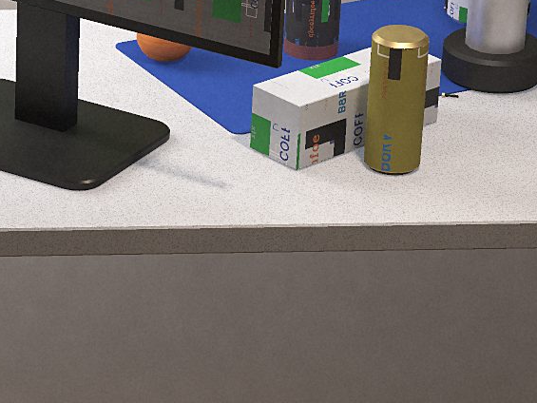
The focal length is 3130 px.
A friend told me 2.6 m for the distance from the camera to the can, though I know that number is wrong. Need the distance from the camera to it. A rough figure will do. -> About 2.9 m
